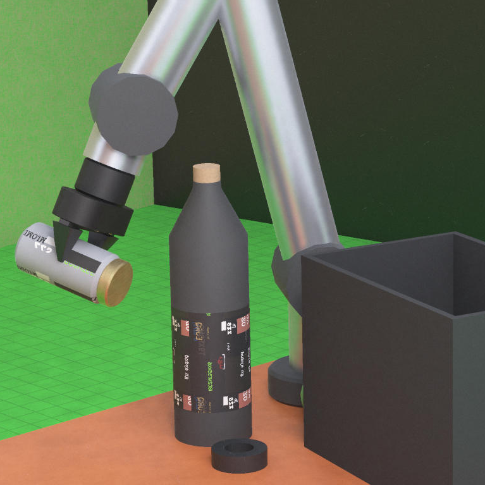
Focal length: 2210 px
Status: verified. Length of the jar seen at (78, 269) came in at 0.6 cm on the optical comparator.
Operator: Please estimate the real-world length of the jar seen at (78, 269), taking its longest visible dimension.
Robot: It looks closer to 14 cm, so I'd double-check that 0.6 cm.
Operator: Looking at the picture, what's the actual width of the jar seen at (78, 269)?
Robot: That'd be about 6 cm.
